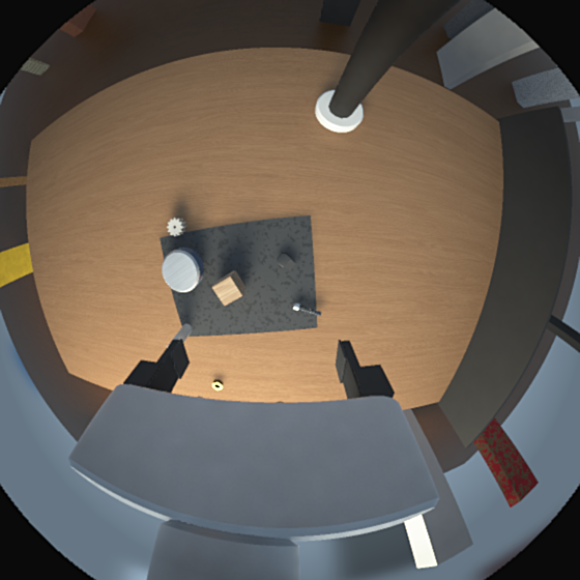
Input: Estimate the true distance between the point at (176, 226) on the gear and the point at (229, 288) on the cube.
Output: They're about 16 centimetres apart.
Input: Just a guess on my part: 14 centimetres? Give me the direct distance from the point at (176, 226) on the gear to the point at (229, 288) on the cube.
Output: That's roughly 16 centimetres.
